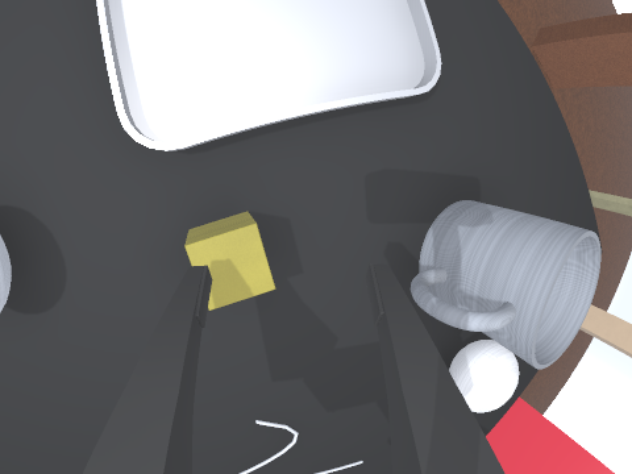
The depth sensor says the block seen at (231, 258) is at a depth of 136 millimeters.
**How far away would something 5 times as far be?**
680 millimeters

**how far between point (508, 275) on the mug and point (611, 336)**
About 1945 millimeters

